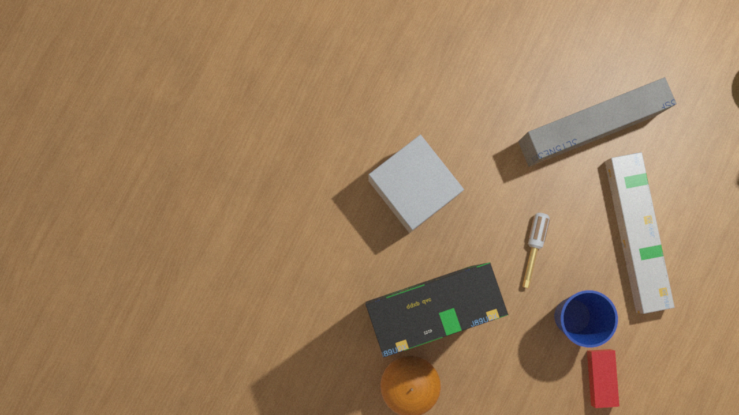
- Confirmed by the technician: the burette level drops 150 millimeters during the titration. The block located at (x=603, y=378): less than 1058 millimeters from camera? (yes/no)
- no
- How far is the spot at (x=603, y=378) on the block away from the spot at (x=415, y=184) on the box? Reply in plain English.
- The distance from the spot at (x=603, y=378) on the block to the spot at (x=415, y=184) on the box is 344 millimeters.
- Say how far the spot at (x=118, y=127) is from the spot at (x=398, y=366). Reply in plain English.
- Going straight from the spot at (x=118, y=127) to the spot at (x=398, y=366) covers 480 millimeters.
